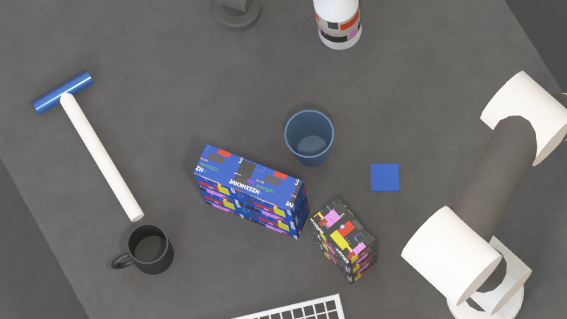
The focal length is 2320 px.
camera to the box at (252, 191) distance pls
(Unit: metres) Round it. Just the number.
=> 3.8
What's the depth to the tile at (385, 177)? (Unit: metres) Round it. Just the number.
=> 4
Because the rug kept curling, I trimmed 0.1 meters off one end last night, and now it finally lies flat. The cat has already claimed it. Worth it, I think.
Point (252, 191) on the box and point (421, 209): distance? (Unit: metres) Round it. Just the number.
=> 0.3
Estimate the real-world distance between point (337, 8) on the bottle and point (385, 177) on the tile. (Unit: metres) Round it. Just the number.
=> 0.3
